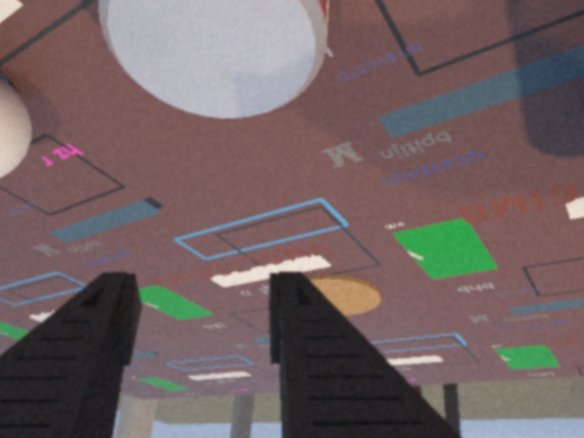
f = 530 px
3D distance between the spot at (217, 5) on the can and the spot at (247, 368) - 0.625 m
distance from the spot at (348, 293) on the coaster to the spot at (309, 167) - 0.182 m
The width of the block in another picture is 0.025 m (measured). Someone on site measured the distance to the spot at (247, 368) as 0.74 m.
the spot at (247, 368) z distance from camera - 0.74 m
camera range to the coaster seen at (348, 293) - 0.47 m
